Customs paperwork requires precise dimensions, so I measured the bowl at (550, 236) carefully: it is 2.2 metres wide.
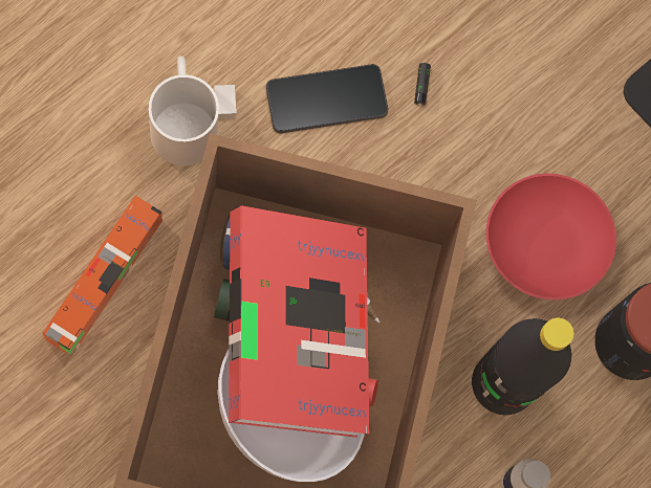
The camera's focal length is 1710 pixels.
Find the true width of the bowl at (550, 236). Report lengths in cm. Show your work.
2.2 metres can't be right, so I'll go by the picture.
Distance ≈ 199.5 cm
Opposite edges: (486, 236), (615, 236)
Apparent span = 615 - 486 = 129 px
Physical span = distance * apparent span / focal length = 199.5 * 129 / 1710 = 15.1 cm
